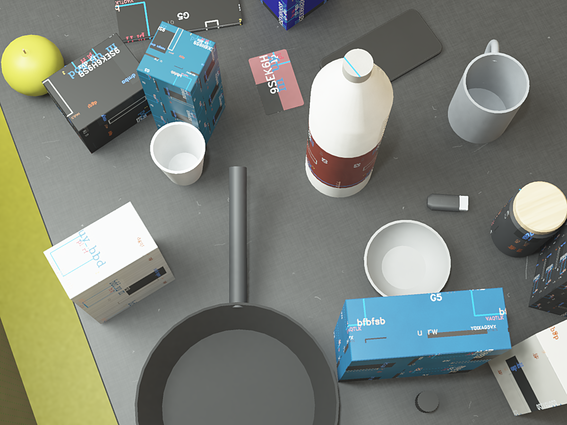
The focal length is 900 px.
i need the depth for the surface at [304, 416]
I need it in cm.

Close to 109.5 centimetres.

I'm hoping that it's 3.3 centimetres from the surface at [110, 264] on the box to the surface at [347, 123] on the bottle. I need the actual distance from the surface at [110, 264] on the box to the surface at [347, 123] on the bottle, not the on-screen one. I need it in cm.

About 29.6 centimetres.

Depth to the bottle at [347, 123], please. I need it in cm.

It's about 94.4 centimetres away.

